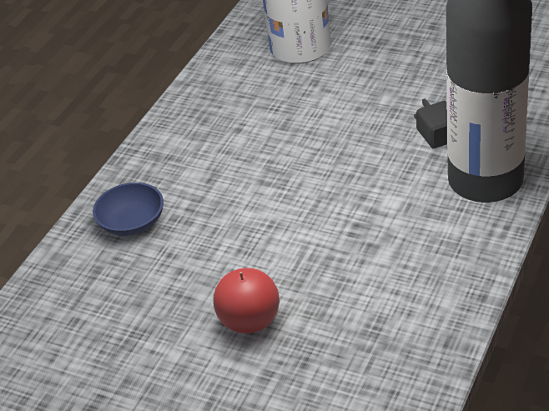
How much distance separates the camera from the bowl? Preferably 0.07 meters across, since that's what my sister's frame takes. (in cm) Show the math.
True span ≈ 7.9 cm
Edges: (93, 209), (162, 209)
Apparent span = 162 − 93 = 69 px
Focal length ≈ 1120 px
Depth = focal length × true span / apparent span = 1120 × 7.9 / 69 = 128.2 cm
